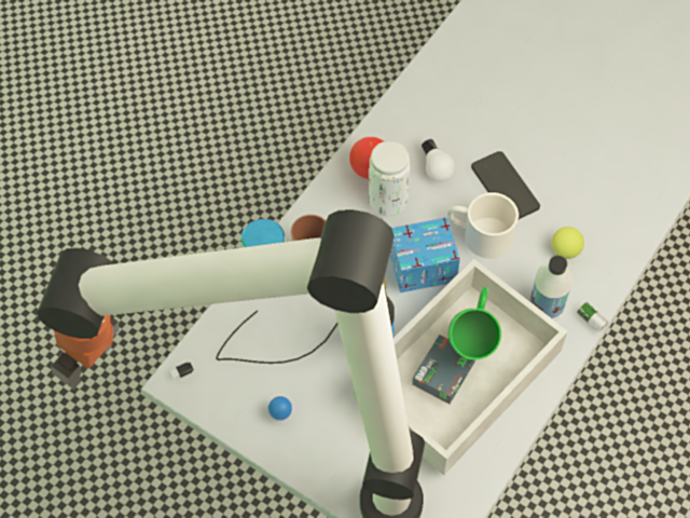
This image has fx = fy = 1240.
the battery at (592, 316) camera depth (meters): 2.09
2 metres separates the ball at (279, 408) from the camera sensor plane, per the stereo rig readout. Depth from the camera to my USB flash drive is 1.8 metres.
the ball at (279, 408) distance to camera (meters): 2
